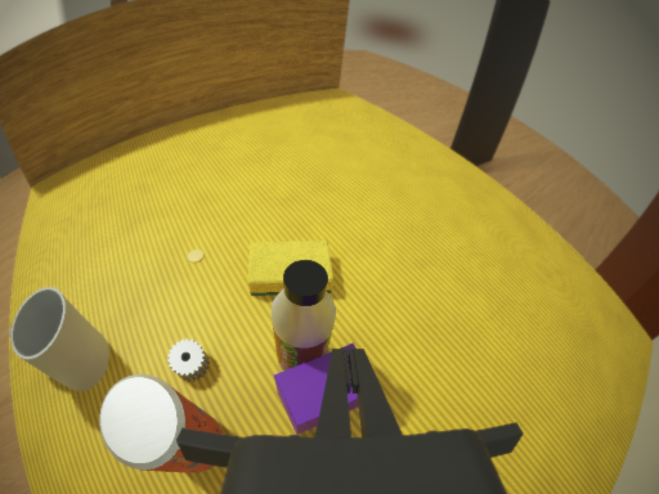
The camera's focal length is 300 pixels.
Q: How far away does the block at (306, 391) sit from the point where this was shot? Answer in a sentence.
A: That's 218 mm.
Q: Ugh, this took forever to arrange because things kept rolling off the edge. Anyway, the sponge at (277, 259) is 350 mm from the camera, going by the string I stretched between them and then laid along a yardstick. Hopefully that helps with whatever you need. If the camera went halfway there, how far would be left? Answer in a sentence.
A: That comes to 175 mm.
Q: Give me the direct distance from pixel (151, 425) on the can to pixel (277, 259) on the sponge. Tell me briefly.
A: 239 mm
